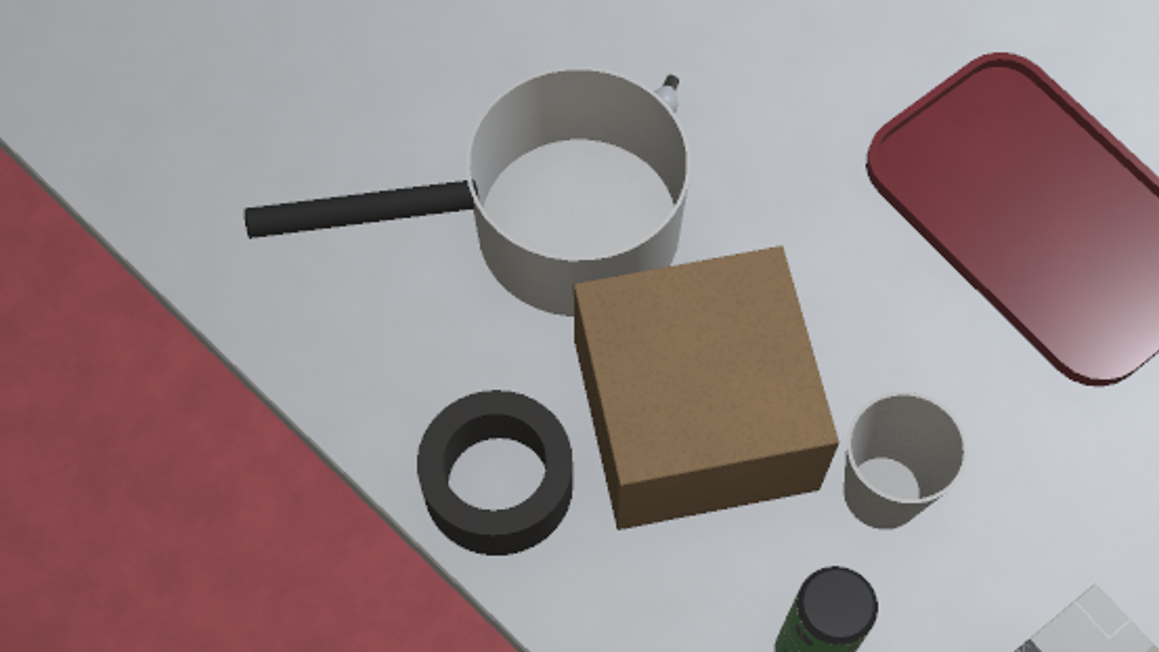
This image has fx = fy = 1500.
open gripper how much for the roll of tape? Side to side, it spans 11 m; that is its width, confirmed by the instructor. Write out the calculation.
11 m can't be right, so I'll go by the picture.
Distance from the camera ≈ 110.0 cm
Endpoints: (418, 472), (571, 472)
Apparent size = 571 − 418 = 153 px
Physical size = distance from the camera × apparent size ÷ focal length = 110.0 × 153 ÷ 1500 = 11.2 cm
